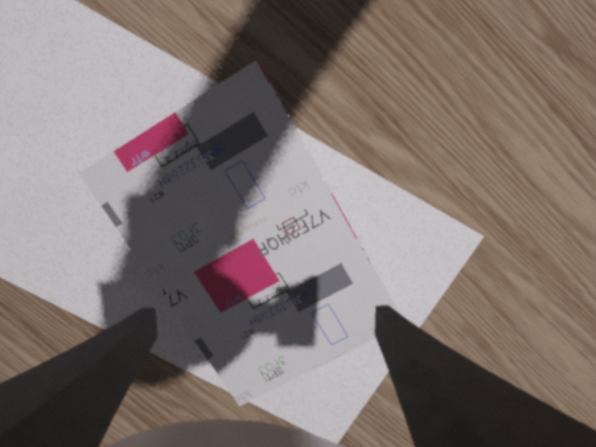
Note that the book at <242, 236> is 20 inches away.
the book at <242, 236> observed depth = 20 inches.
